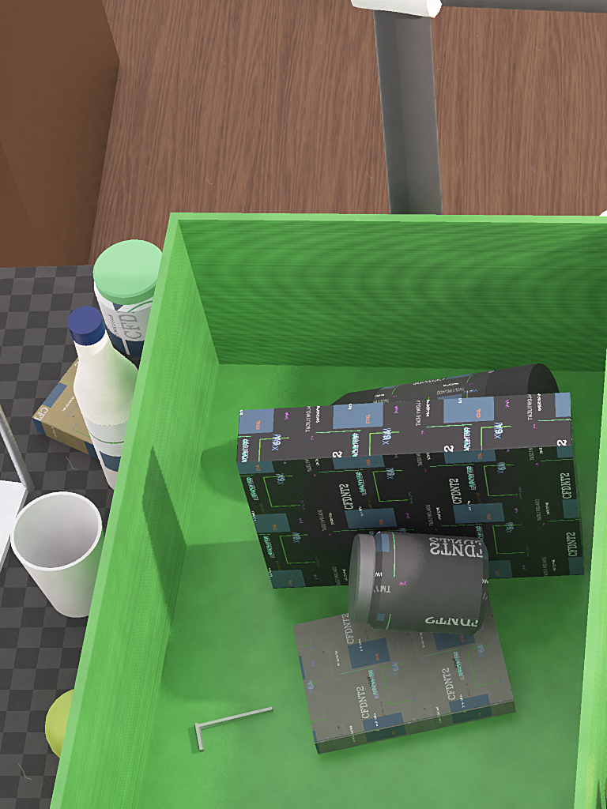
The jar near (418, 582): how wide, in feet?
Around 0.3 feet across.
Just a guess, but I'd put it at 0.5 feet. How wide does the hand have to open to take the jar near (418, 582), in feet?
I'd estimate 0.3 feet.
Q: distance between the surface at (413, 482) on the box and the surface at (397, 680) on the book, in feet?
Looks like 0.6 feet.
